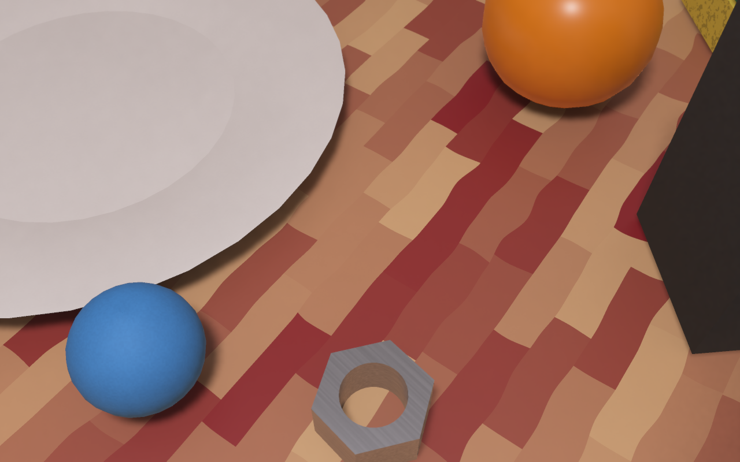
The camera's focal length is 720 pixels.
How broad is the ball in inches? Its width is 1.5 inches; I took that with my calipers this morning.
1.5
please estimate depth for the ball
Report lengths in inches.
7.7
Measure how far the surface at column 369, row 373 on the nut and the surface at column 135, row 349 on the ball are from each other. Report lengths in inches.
2.7
